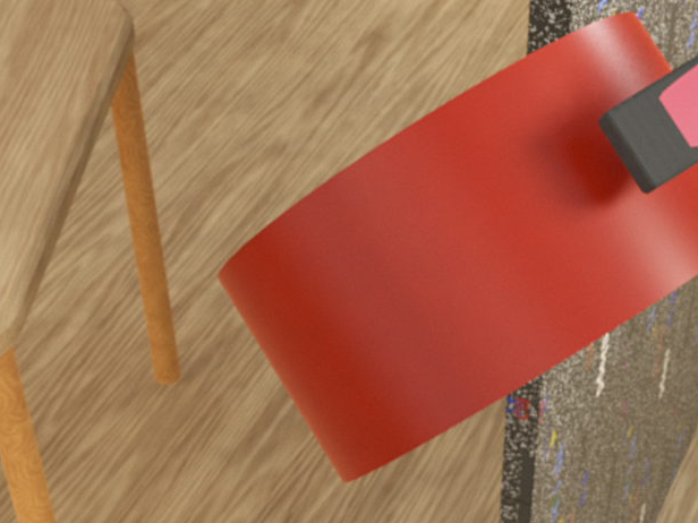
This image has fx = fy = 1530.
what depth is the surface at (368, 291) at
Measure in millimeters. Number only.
269
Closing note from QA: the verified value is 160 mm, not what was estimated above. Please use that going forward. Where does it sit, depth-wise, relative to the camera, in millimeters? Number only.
160
